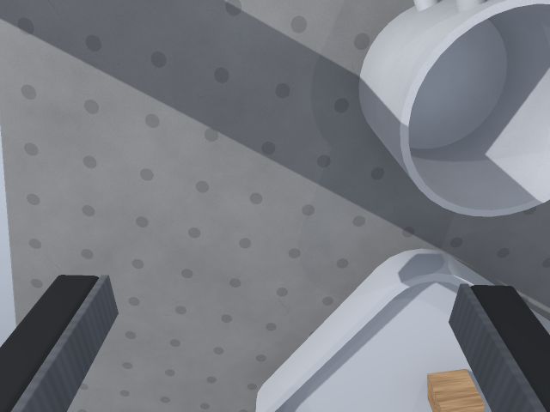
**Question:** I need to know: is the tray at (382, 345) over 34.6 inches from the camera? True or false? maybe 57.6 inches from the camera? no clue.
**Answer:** False

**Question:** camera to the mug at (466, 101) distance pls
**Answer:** 8.3 inches

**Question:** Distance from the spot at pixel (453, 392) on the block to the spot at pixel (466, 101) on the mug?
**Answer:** 8.4 inches

